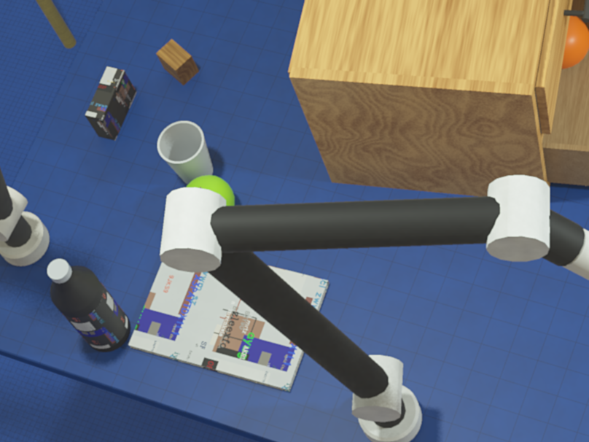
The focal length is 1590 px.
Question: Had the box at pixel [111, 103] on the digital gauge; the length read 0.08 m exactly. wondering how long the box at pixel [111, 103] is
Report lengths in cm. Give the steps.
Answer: Actual size ~ 8.0 cm (given)
Answer: 8.0 cm
